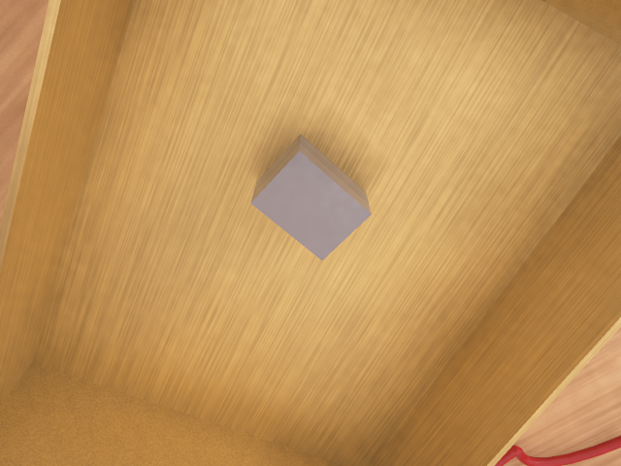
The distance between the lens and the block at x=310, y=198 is 198 millimetres.
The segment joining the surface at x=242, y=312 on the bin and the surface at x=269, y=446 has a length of 91 millimetres.
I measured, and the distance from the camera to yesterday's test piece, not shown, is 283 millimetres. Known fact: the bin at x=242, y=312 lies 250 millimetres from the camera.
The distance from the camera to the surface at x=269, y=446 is 287 millimetres.
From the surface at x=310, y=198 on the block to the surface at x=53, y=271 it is 128 millimetres.
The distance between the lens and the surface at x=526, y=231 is 230 millimetres.
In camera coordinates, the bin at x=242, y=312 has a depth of 250 millimetres.
